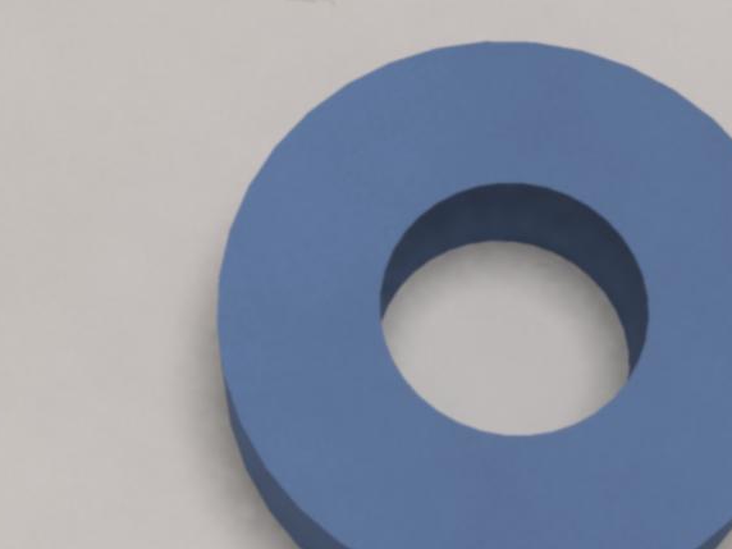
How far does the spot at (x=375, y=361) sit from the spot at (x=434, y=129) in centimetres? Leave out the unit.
3.1

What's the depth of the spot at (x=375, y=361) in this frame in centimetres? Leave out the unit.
26.6

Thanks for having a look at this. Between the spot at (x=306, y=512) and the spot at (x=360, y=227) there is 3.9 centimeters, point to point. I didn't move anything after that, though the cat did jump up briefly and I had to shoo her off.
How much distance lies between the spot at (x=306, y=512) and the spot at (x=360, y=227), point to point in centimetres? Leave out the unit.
3.9

